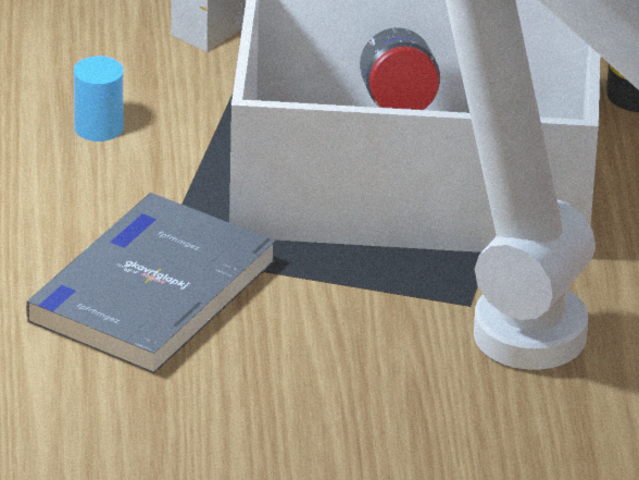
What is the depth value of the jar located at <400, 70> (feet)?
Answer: 15.6 ft
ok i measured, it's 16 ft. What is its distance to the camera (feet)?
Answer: 16 ft
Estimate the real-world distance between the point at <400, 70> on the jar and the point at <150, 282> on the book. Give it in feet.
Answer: 1.2 ft
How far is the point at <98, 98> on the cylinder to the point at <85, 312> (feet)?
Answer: 1.2 ft
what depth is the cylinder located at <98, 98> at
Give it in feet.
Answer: 16.3 ft
